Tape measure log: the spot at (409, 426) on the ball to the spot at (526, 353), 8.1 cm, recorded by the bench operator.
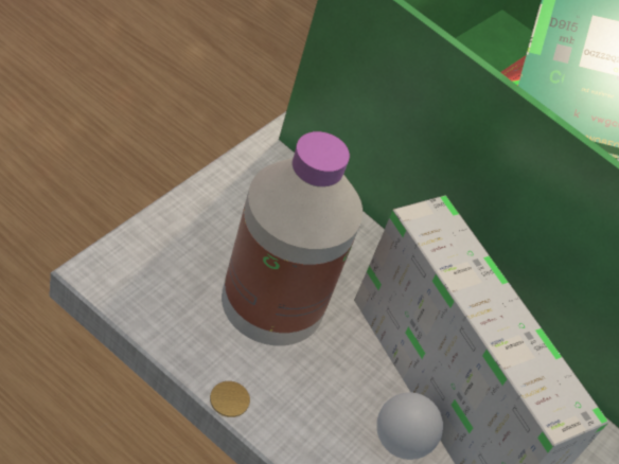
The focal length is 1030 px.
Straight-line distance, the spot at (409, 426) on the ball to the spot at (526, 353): 8.1 cm.
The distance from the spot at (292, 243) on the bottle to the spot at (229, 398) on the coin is 11.1 cm.
